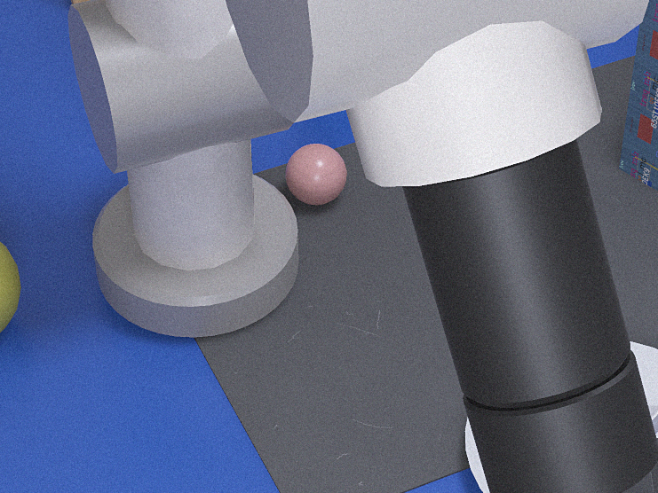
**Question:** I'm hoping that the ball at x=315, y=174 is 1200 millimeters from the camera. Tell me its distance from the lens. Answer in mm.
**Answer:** 1149 millimeters

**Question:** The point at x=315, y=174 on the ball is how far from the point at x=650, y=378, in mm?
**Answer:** 252 millimeters

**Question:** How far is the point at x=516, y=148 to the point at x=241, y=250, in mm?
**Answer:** 597 millimeters

